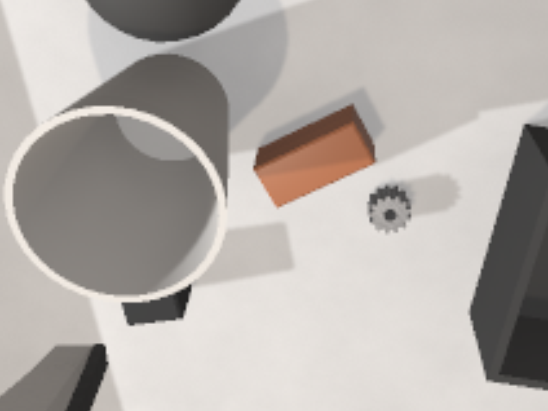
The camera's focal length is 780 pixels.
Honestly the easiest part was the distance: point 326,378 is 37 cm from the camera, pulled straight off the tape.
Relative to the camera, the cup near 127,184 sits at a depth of 30 cm.
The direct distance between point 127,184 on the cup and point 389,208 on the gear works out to 10.2 cm.
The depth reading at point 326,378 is 37 cm.
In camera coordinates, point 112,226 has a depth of 28.1 cm.
